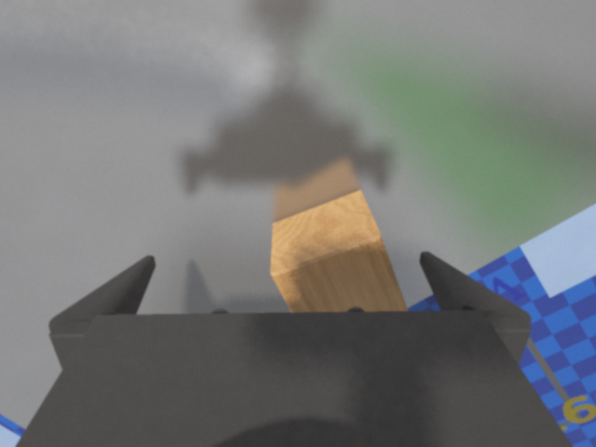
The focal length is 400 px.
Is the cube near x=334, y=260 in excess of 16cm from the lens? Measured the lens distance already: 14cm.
no

